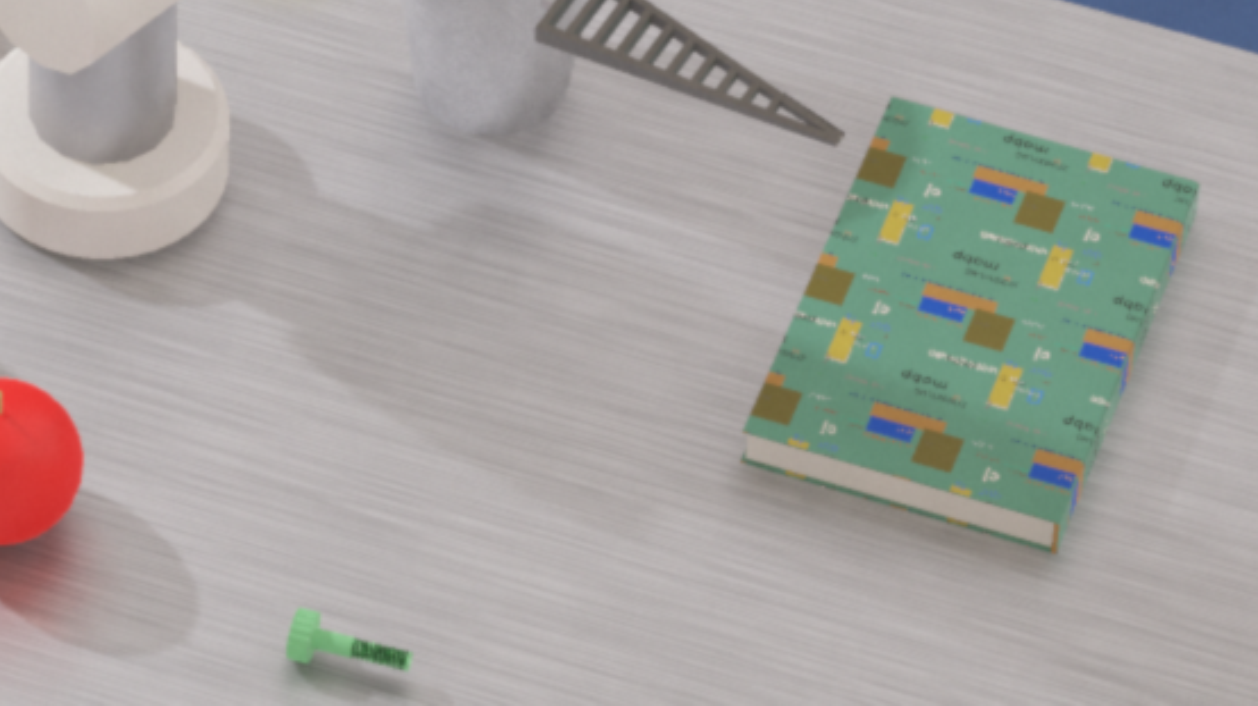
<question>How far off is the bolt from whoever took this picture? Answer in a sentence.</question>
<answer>The camera is separated from the bolt by 3.58 meters.</answer>
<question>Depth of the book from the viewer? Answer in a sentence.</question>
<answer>Along the camera's viewing axis, the book is 3.67 meters out.</answer>
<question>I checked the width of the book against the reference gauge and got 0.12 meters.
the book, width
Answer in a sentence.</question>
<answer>The width across the book works out to 0.12 meters.</answer>
